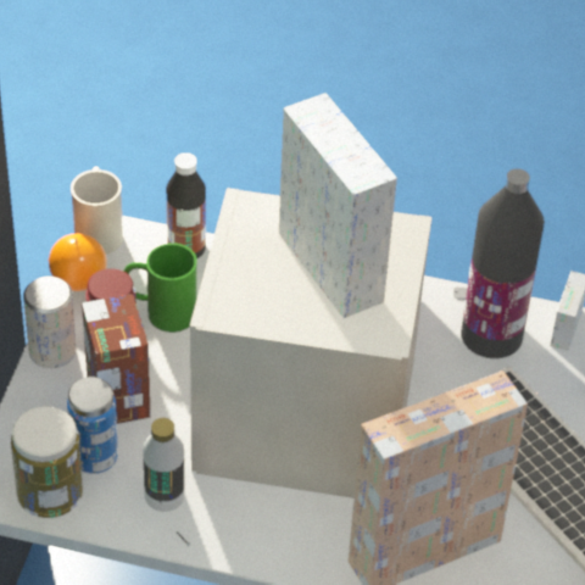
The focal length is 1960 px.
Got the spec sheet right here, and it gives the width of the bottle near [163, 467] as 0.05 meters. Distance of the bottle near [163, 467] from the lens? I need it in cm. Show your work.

Physical span: about 5.0 cm (as stated)
Opposite edges: (144, 465), (183, 464)
Span in the image = sqrt((183 - 144)^2 + (465 - 464)^2) = 39 px
Depth = focal length * physical span / span in the image = 1960 * 5.0 / 39 = 251.3 cm
